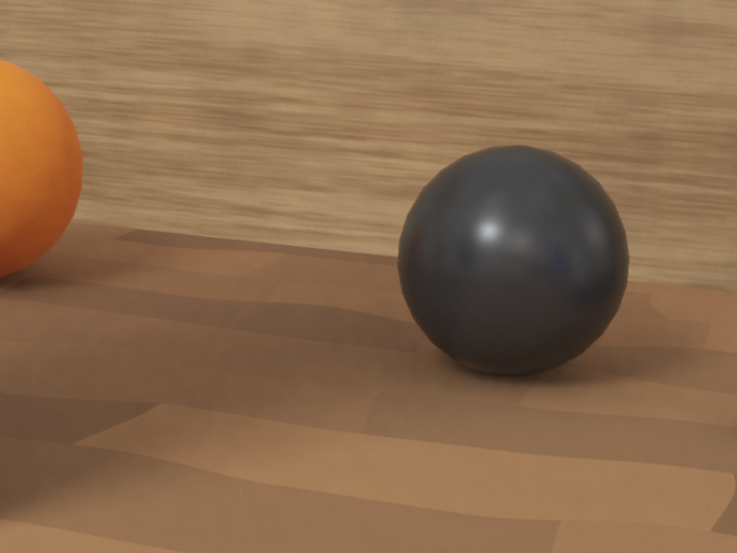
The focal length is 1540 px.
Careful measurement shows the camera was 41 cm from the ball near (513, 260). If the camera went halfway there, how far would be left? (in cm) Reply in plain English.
That comes to 20.5 centimeters.

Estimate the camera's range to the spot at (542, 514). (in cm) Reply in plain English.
The depth is 33.1 centimeters.

